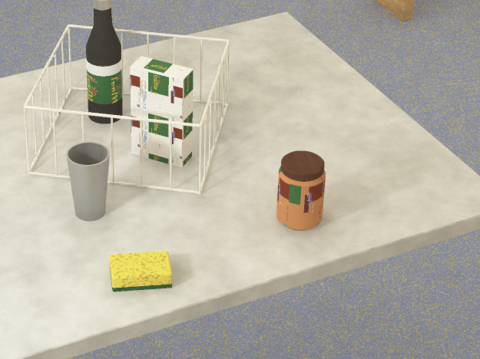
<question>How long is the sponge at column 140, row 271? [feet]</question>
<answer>0.3</answer>
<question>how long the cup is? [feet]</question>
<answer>0.4</answer>
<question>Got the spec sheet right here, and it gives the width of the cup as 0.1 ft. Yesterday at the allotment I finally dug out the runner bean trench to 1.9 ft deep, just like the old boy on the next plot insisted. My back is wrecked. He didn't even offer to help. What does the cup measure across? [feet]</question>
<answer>0.1</answer>
